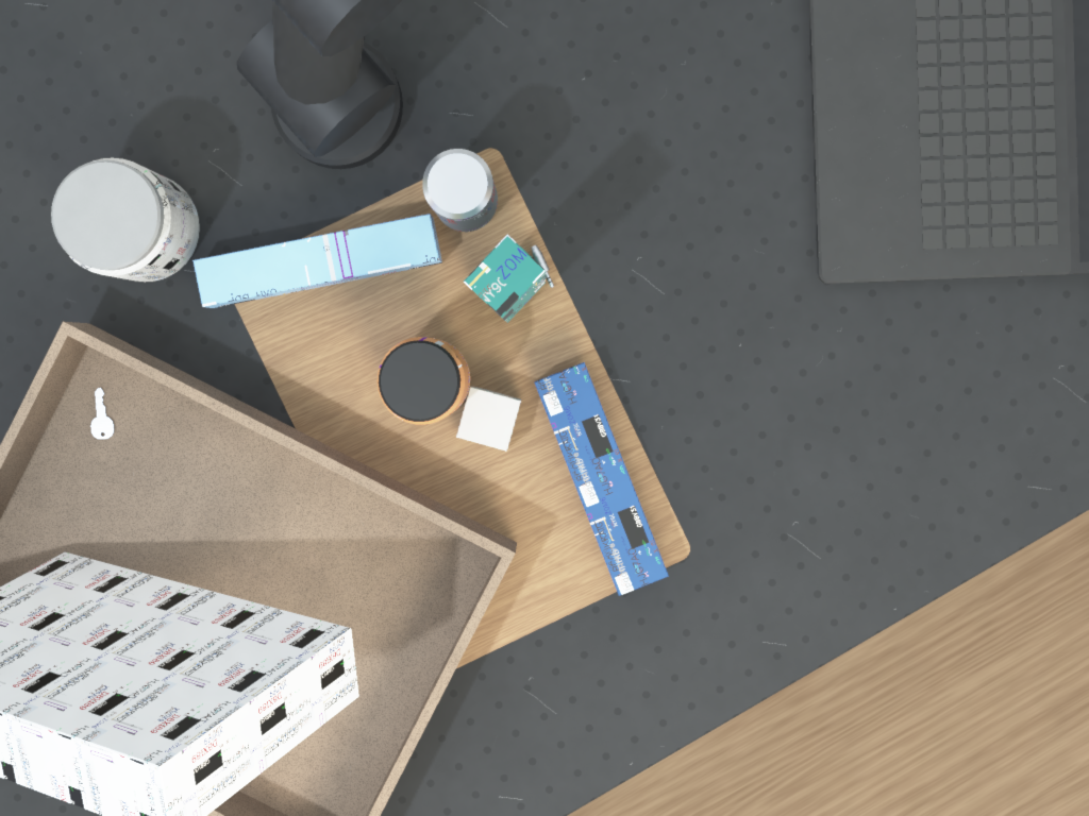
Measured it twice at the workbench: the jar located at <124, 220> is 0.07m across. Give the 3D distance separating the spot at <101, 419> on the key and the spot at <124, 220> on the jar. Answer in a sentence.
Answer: The 3D distance between the spot at <101, 419> on the key and the spot at <124, 220> on the jar comes to 0.17m.
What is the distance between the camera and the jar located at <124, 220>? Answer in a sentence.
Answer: In camera coordinates, the jar located at <124, 220> has a depth of 1.01m.
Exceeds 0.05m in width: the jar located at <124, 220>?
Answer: Yes
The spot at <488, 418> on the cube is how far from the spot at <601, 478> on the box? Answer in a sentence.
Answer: Measured point to point, the spot at <601, 478> on the box and the spot at <488, 418> on the cube are 0.08m apart.
